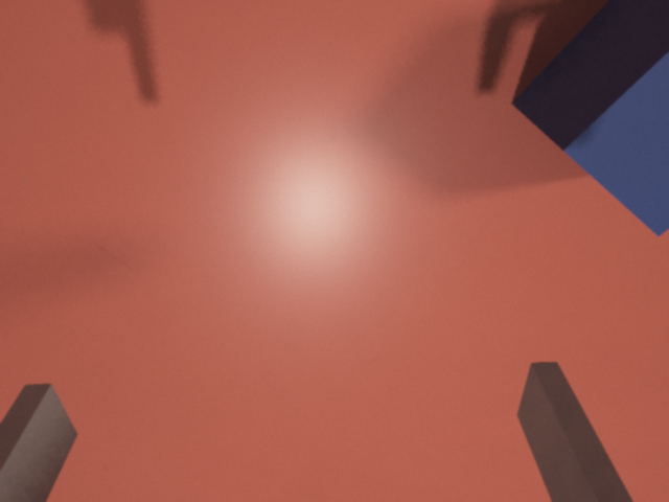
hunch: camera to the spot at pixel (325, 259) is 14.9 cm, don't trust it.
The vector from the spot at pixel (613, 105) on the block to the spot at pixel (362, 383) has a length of 16.6 cm.
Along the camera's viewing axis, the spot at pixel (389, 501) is 29.8 cm out.
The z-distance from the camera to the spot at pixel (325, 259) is 20.2 cm.
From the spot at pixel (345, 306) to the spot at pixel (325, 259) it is 2.6 cm.
